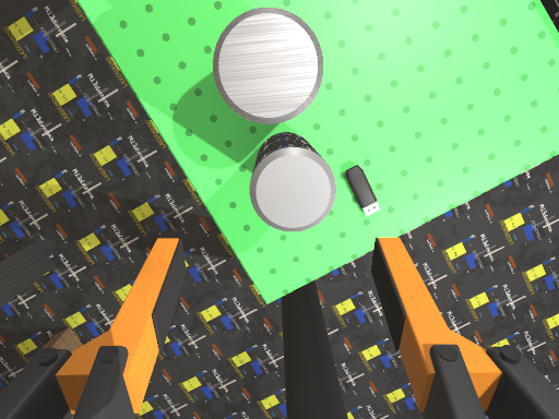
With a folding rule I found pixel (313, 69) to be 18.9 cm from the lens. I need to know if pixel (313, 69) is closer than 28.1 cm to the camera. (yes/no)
Yes
